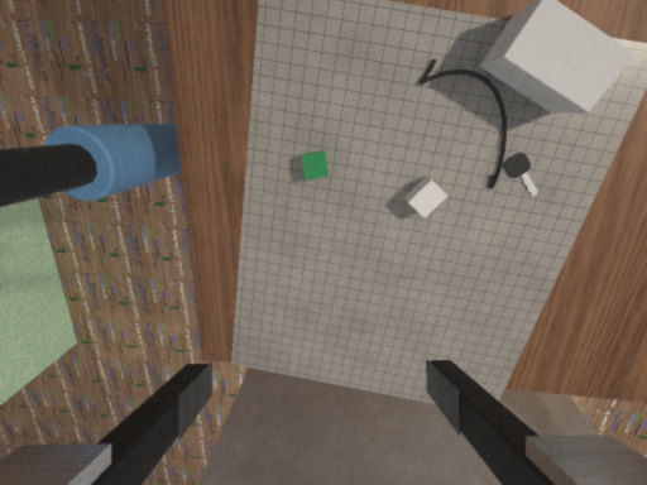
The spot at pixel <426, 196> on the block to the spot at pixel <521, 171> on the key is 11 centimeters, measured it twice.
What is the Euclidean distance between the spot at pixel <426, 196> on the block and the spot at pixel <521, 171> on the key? 11 centimeters
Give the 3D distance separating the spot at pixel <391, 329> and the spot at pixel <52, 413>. 227.1 centimeters
